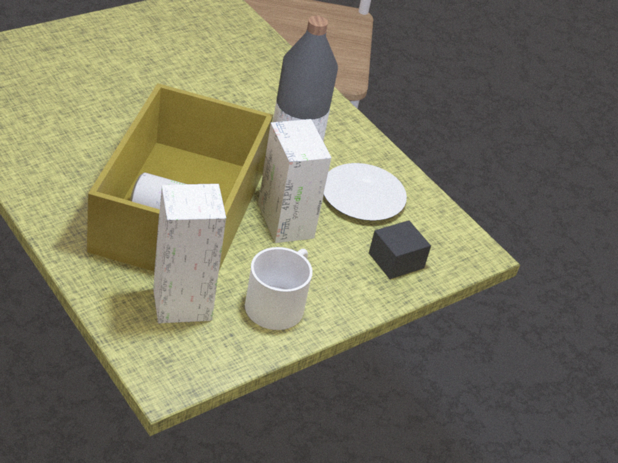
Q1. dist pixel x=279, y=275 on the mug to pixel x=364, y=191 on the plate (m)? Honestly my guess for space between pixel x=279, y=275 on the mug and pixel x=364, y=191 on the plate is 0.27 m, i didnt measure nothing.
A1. 0.29 m.

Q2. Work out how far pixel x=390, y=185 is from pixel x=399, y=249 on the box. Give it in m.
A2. 0.21 m.

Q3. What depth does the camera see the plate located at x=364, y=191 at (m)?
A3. 1.91 m.

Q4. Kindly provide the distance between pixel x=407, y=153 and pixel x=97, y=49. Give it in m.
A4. 1.55 m.

